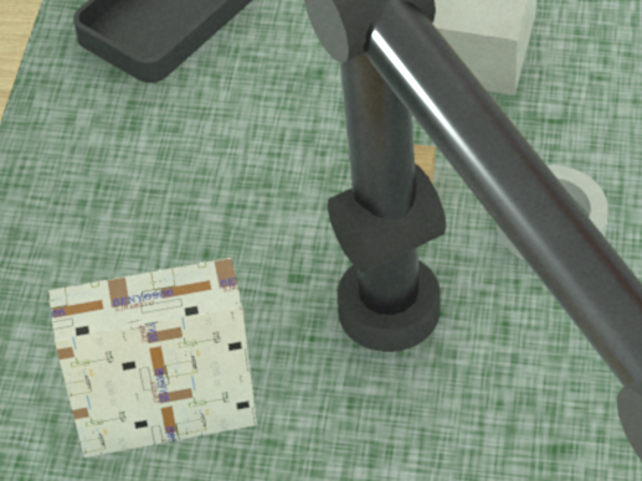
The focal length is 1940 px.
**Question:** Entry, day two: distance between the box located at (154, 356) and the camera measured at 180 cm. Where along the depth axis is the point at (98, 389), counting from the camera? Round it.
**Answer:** ~182 cm

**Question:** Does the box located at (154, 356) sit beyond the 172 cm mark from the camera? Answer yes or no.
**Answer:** yes

